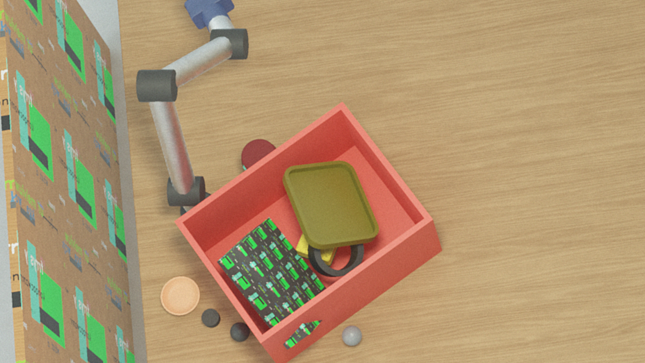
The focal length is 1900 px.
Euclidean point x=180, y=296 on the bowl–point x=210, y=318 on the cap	0.09 m
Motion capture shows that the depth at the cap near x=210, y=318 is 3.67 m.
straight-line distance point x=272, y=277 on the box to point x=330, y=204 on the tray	0.18 m
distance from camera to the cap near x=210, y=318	3.67 m
